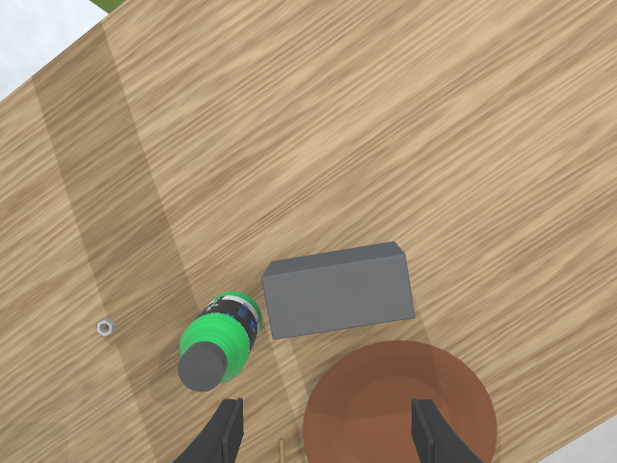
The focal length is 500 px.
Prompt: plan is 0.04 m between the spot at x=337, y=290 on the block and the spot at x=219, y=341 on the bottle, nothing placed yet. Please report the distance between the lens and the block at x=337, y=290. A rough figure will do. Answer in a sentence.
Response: Relative to the camera, the block at x=337, y=290 sits at a depth of 0.36 m.

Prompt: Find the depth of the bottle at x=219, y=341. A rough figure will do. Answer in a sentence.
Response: The distance between the lens and the bottle at x=219, y=341 is 0.34 m.

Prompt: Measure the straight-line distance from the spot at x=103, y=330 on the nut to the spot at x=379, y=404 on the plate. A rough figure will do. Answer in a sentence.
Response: A string stretched from the spot at x=103, y=330 on the nut to the spot at x=379, y=404 on the plate would measure 0.25 m.

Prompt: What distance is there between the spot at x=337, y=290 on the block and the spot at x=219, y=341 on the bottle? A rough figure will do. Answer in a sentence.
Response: The vector from the spot at x=337, y=290 on the block to the spot at x=219, y=341 on the bottle has a length of 0.09 m.

